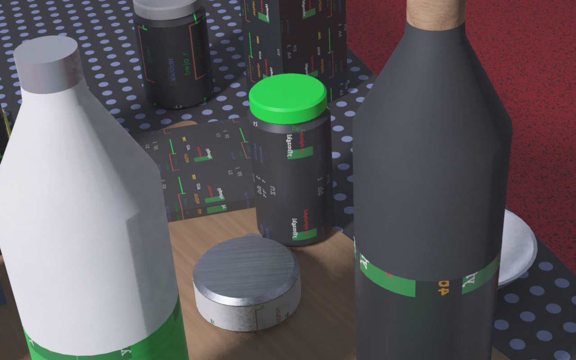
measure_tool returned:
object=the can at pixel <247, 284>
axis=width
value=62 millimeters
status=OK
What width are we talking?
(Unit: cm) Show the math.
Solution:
Actual span = 6.2 cm (as stated)
Answer: 6.2 cm
